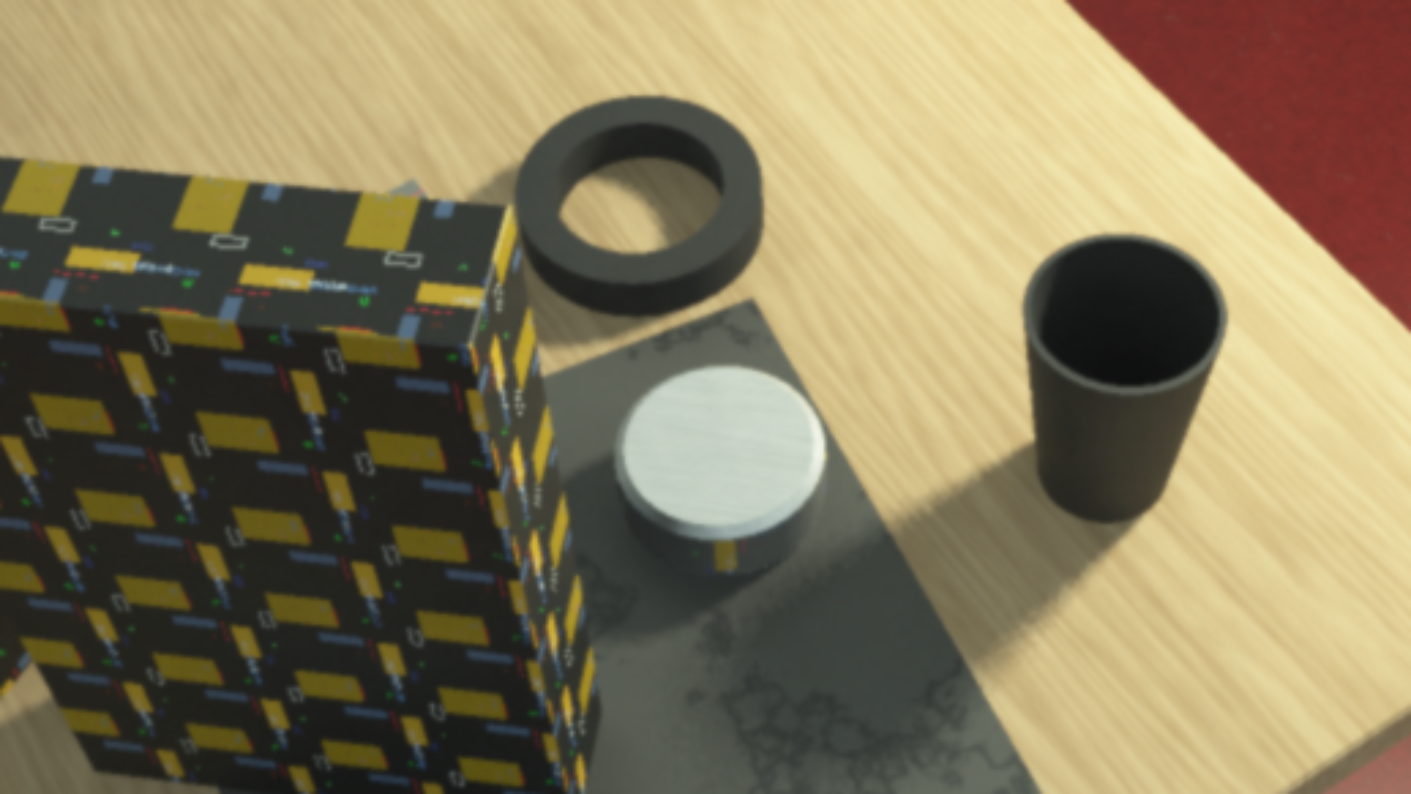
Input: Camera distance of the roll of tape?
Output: 1044 millimeters.
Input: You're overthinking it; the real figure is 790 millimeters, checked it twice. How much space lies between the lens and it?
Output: 790 millimeters.
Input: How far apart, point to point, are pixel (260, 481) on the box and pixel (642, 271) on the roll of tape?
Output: 248 millimeters.
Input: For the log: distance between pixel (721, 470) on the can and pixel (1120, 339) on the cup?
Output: 129 millimeters.
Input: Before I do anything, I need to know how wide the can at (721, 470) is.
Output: 62 millimeters.
